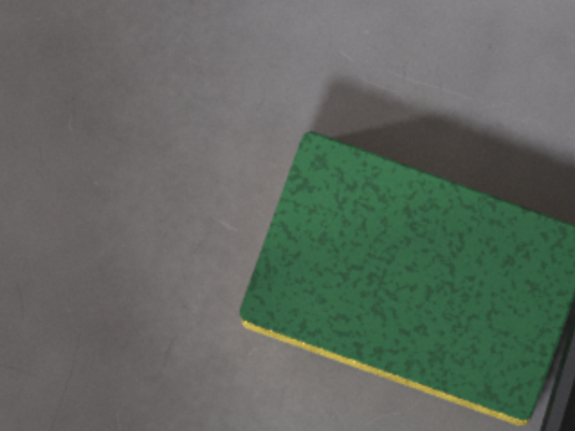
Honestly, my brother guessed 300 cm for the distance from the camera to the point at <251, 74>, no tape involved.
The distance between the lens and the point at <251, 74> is 222 cm.
